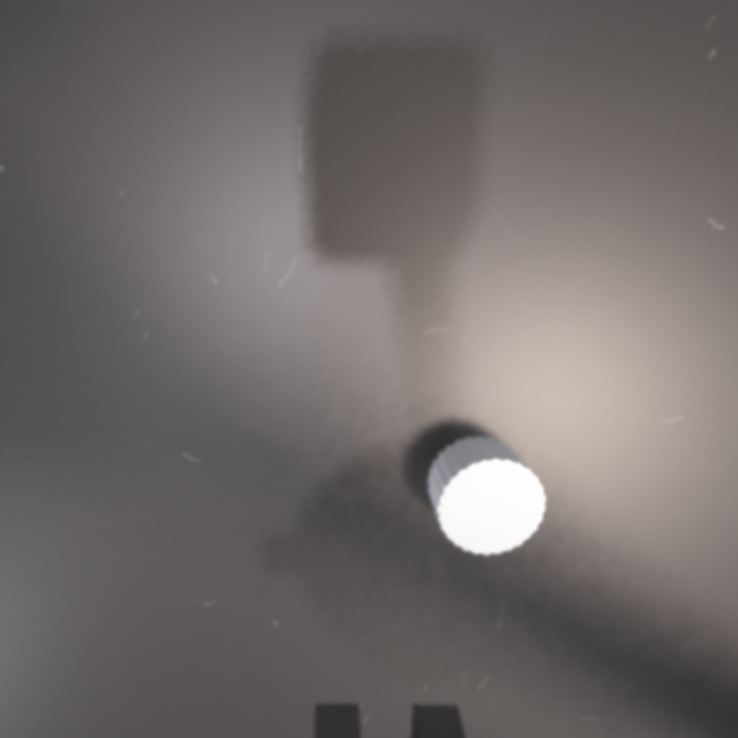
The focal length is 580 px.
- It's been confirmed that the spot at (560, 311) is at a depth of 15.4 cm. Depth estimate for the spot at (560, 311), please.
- 15.4 cm
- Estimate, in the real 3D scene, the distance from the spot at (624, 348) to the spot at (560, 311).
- 2 cm
